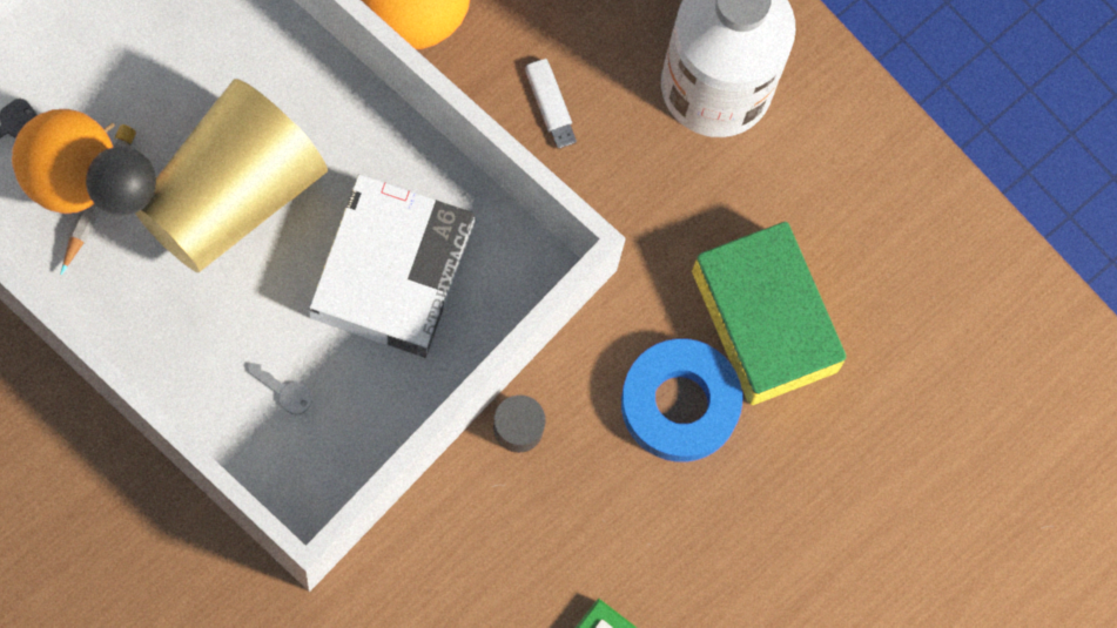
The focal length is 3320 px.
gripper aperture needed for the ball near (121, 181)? 0.04 m.
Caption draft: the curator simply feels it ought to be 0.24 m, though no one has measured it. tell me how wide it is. 0.04 m.
